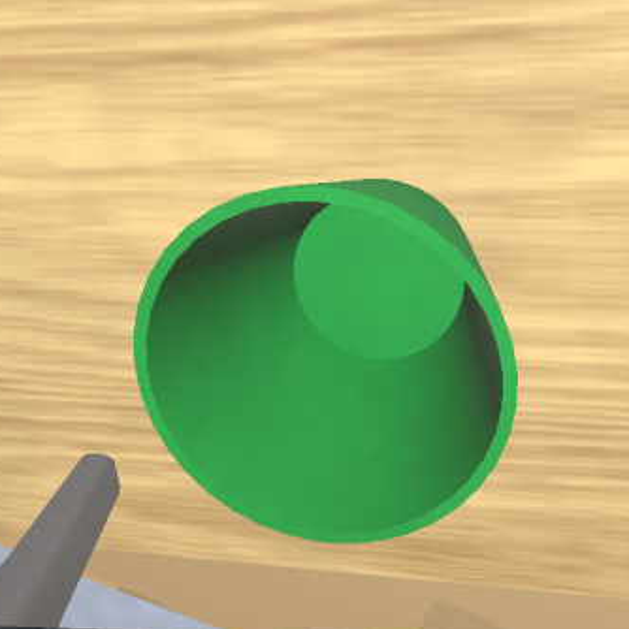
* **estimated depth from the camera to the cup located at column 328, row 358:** 22.9cm
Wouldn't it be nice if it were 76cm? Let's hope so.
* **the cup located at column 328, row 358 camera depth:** 22.9cm
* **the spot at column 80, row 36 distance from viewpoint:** 22.6cm
